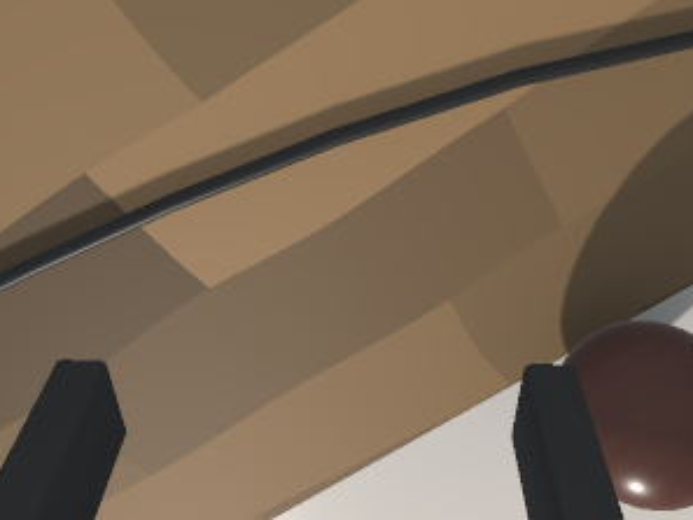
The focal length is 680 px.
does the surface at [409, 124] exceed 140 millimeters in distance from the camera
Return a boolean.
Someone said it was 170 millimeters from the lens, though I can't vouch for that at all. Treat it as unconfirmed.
true
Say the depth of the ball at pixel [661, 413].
220 millimeters
